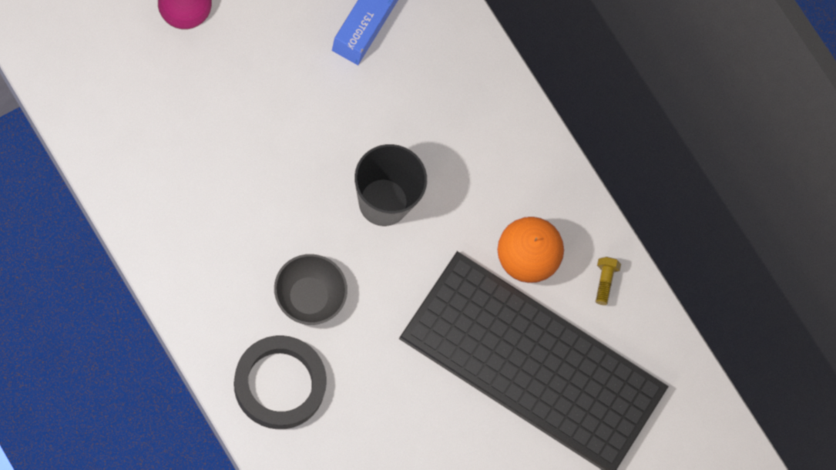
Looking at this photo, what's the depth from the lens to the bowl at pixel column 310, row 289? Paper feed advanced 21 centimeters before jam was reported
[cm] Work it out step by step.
True size ≈ 8.7 cm
Edges: (273, 289), (347, 289)
Size in pixels = 347 − 273 = 74 px
Focal length ≈ 2930 px
Depth = focal length × true size / size in pixels = 2930 × 8.7 / 74 = 344.5 cm
